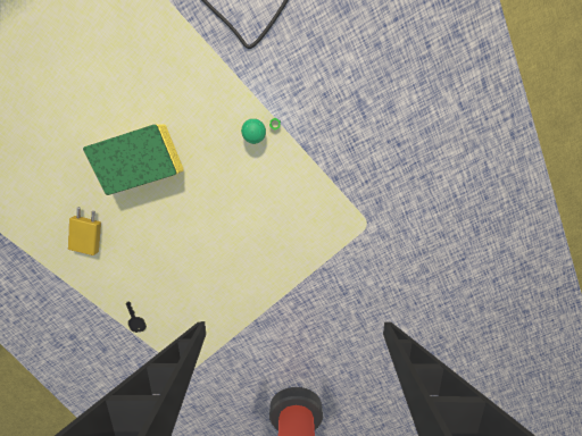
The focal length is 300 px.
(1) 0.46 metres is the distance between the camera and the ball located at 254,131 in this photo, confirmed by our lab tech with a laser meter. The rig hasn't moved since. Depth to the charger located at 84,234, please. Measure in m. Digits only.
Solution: 0.537
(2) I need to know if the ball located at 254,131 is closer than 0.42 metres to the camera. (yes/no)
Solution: no
